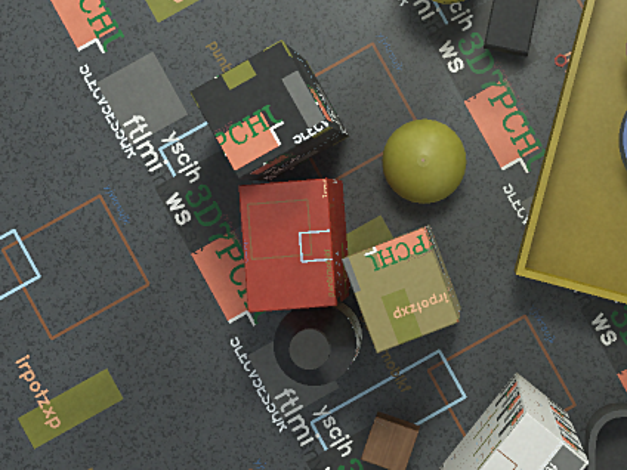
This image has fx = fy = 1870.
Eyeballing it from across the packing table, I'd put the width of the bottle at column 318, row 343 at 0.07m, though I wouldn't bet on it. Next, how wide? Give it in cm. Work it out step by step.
Depth ≈ 144.0 cm
Opposite edges: (274, 352), (361, 338)
Size in pixels = √((361 − 274)² + (352 − 338)²) = 88 px
Actual size = depth × size in pixels ÷ focal length = 144.0 × 88 ÷ 1870 = 6.8 cm
